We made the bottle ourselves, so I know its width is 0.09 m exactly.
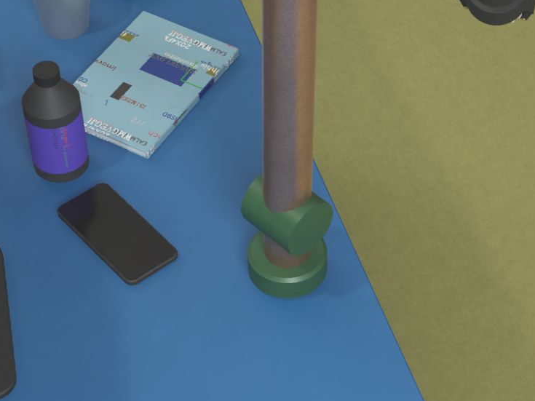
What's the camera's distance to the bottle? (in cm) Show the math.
Physical size ≈ 9.0 cm (from the question)
Edge pixels: (26, 126), (82, 116)
Apparent size = √((82 - 26)² + (126 - 116)²) = 57 px
Focal length ≈ 1570 px
Distance = focal length · physical size / apparent size = 1570 · 9.0 / 57 = 247.9 cm
